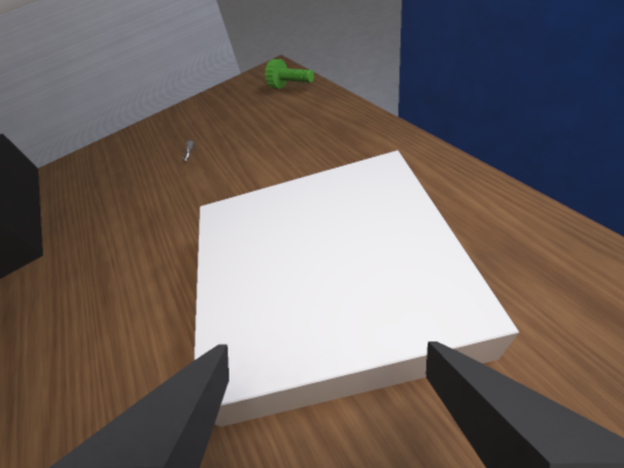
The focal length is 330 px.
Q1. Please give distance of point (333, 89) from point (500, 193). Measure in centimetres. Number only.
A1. 28

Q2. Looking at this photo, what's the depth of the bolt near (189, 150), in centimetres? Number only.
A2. 42

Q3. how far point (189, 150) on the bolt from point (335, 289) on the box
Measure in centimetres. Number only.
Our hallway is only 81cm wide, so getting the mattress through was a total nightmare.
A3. 31

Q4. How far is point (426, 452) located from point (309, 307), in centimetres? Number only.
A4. 10

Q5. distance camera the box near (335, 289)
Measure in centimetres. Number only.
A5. 21

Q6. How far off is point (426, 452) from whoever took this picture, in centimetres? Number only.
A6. 18

